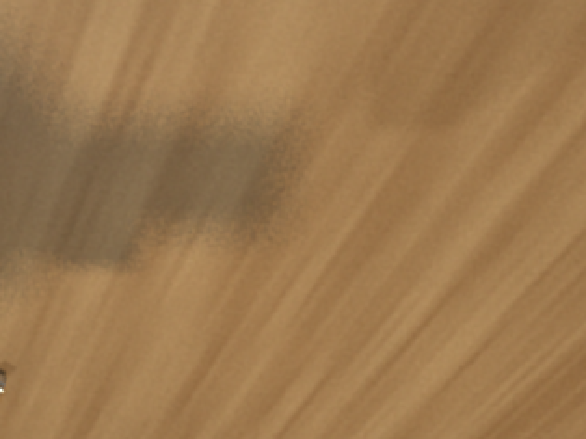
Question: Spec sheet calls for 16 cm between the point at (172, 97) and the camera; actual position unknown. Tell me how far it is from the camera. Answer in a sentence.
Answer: It's roughly 13.4 cm from the lens.

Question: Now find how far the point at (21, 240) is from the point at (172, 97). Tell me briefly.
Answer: About 5 cm apart.

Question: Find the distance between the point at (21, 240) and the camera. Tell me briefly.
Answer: Looks like 15 cm.

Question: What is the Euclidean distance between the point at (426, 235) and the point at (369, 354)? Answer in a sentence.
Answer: I get 3.8 cm.

